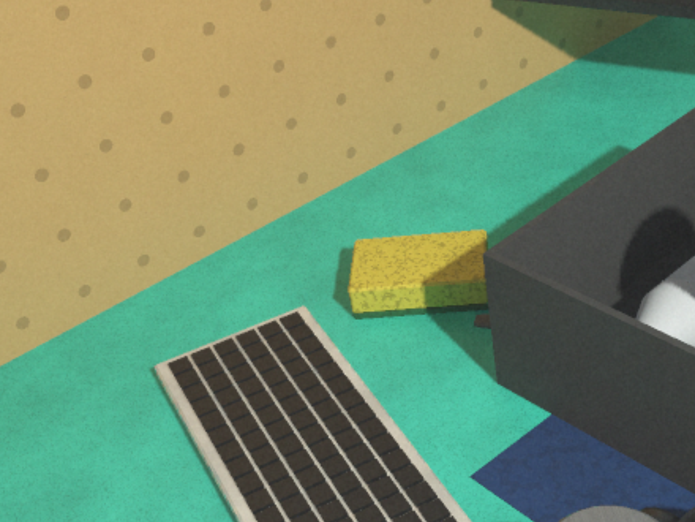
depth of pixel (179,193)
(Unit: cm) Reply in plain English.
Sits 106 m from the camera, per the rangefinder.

106 m can't be right. It looks like about 106 centimetres.

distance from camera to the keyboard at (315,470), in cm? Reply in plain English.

It's roughly 83.4 centimetres from the lens.

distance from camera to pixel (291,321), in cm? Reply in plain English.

Pixel (291,321) sits about 97.6 centimetres away.

